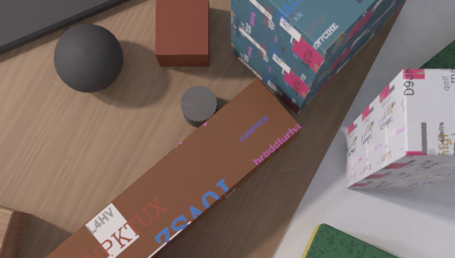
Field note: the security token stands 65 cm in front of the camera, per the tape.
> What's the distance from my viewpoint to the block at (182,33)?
50.3 cm
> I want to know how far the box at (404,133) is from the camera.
34.4 cm
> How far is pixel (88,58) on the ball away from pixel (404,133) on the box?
22 cm
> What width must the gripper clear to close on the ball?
4.2 cm
